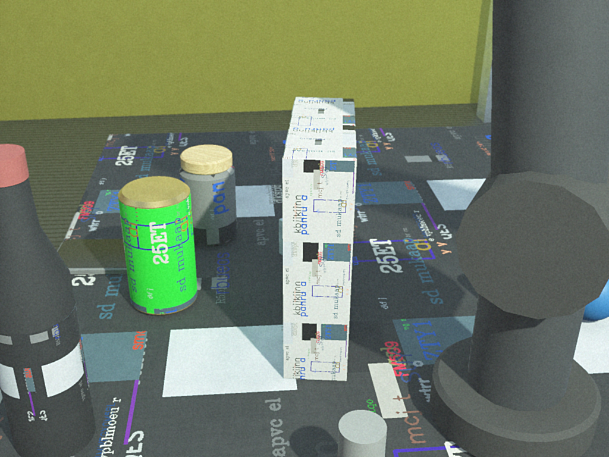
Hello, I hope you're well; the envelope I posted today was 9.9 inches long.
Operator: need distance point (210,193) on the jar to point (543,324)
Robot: 16 inches
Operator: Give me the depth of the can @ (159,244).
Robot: 25.6 inches
